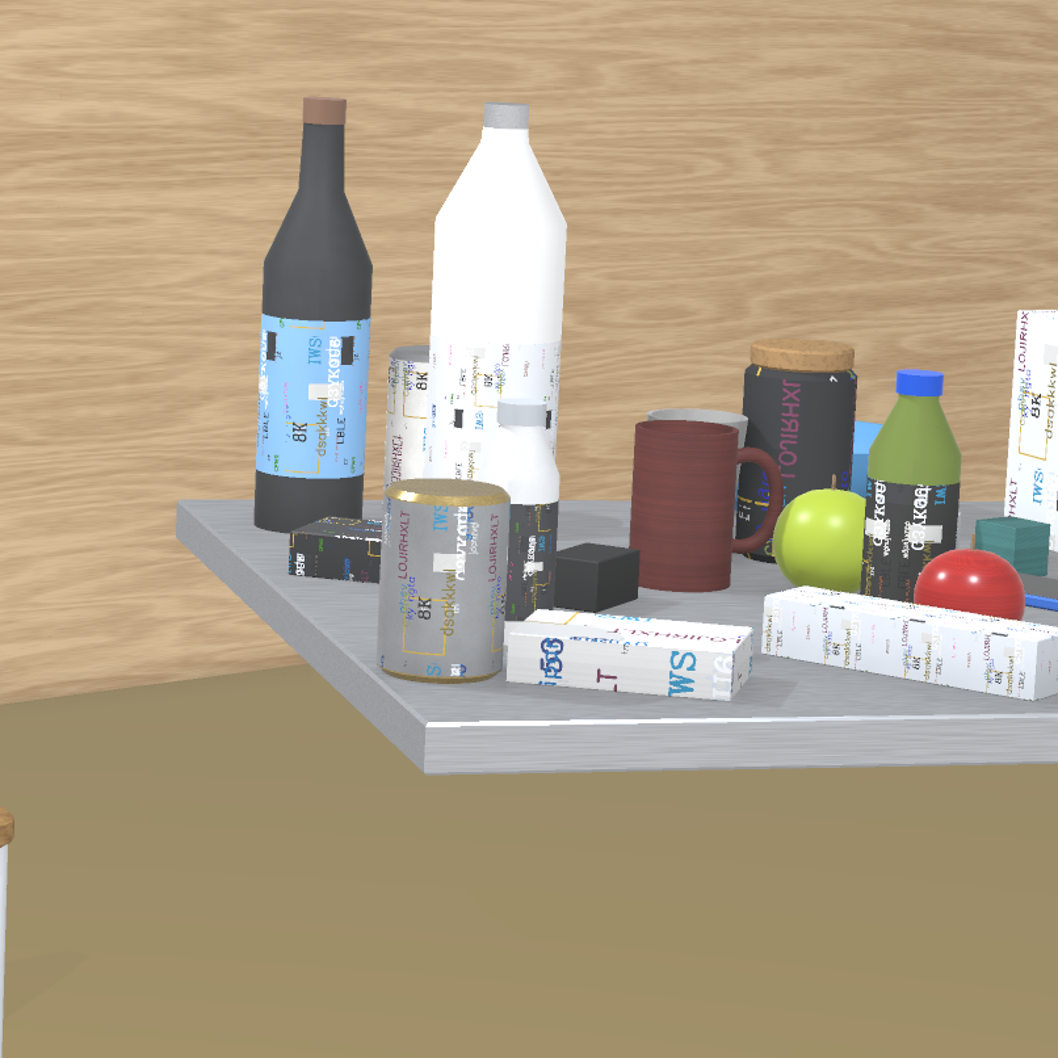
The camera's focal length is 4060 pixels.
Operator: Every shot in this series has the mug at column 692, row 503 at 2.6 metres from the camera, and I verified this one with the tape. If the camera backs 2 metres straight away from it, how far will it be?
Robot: 4.6 metres
